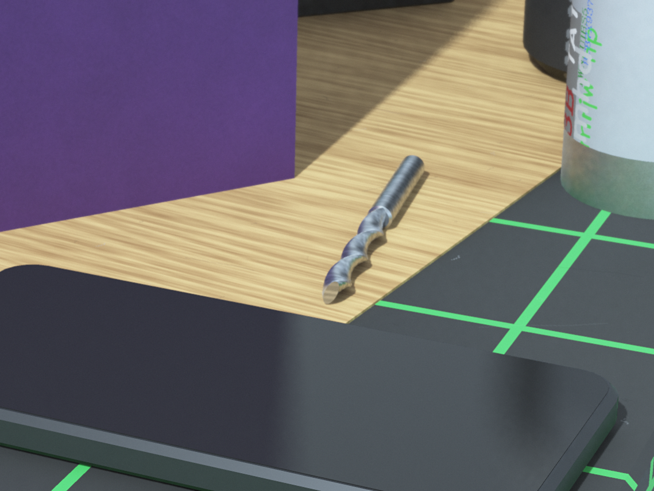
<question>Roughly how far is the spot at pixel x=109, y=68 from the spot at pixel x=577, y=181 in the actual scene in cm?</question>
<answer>12.1 centimetres</answer>
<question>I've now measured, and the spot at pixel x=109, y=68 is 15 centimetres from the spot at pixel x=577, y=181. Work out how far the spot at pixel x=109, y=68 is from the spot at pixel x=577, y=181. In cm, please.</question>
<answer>15 centimetres</answer>
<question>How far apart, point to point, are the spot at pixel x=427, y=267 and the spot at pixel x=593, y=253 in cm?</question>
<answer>5.1 centimetres</answer>
